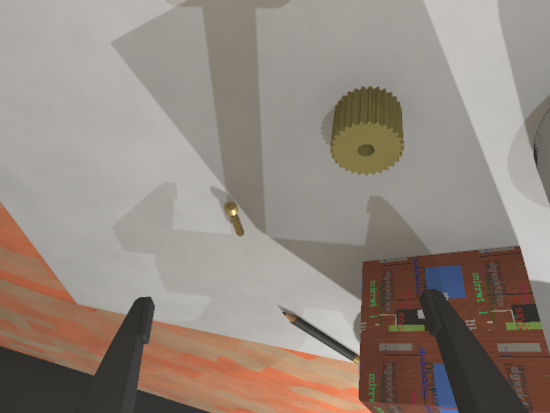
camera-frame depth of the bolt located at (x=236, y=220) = 23.3 centimetres
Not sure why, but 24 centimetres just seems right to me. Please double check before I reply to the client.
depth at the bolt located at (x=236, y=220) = 23.3 centimetres
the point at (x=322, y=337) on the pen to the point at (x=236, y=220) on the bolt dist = 16.8 centimetres
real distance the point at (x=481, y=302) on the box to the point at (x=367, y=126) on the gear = 12.3 centimetres
